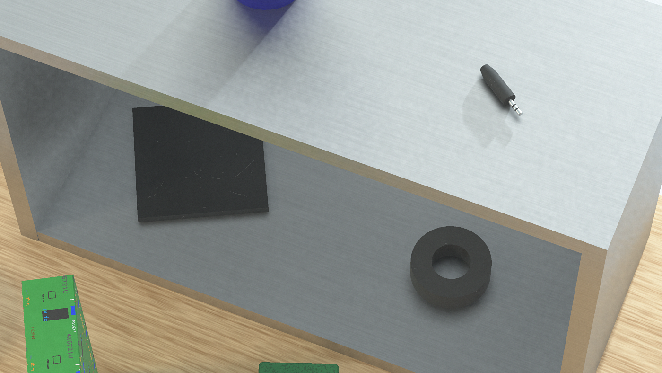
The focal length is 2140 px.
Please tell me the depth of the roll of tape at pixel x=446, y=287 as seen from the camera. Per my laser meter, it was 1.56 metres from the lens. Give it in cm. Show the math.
Distance from the camera ≈ 156.0 cm (from the question)
Answer: 156.0 cm
